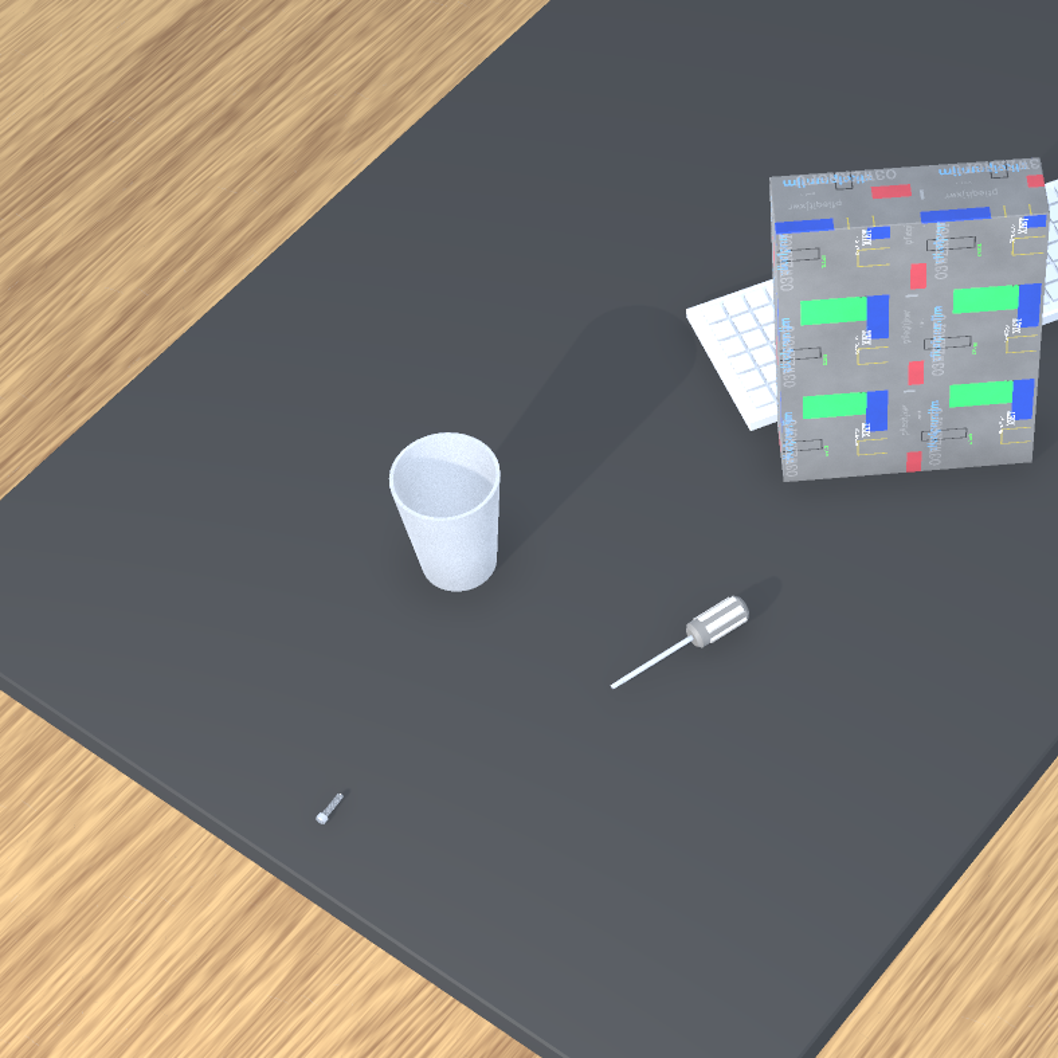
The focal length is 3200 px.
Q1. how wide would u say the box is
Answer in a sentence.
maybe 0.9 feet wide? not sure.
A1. The box has a width of 0.7 feet.

